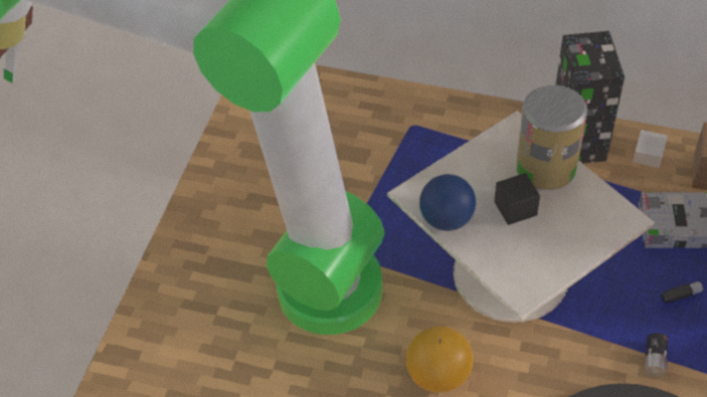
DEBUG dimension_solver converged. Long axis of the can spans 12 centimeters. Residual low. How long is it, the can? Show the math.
Actual span ≈ 12.0 cm (given)
No estimate is needed, so the answer is 12.0 cm.
